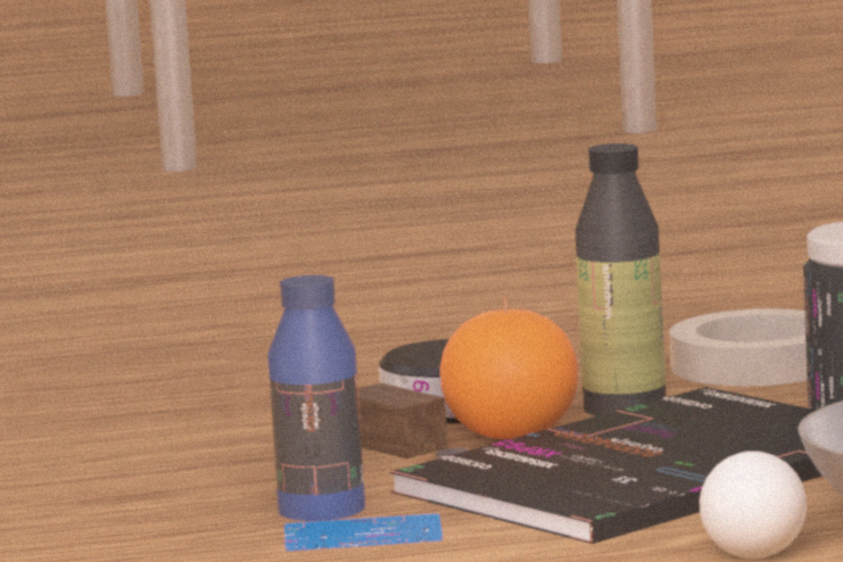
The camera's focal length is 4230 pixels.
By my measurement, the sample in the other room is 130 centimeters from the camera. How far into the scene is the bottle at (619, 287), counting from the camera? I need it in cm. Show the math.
Physical size ≈ 5.0 cm
Edges: (577, 281), (660, 276)
Apparent size = √((660 - 577)² + (281 - 276)²) = 83 px
Distance from the camera = focal length · physical size / apparent size = 4230 · 5.0 / 83 = 254.8 cm
